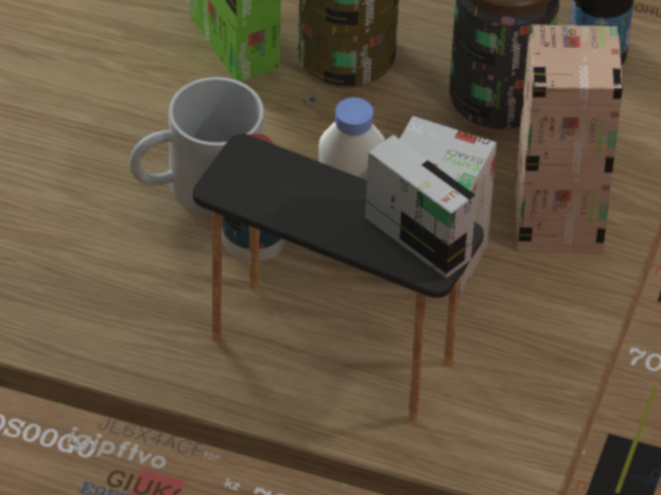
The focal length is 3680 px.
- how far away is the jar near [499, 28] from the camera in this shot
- Roughly 303 cm.
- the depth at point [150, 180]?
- Roughly 304 cm.
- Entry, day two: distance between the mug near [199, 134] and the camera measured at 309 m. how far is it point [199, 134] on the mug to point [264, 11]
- Roughly 12 cm.
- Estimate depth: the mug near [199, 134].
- 309 m can't be right. It looks like about 309 cm.
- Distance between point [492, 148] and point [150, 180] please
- Roughly 30 cm.
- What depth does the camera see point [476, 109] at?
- Roughly 311 cm.
